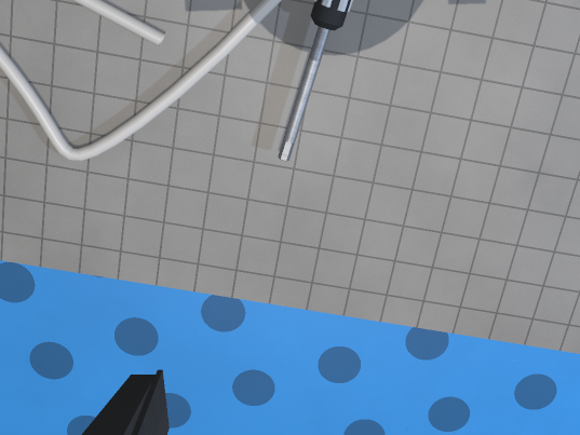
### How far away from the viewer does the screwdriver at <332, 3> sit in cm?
34.6

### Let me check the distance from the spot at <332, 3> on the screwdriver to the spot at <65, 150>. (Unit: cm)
15.1

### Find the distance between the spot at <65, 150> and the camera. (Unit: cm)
38.6

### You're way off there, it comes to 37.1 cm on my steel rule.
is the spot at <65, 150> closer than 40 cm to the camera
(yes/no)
yes

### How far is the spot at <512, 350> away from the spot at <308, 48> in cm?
19.7

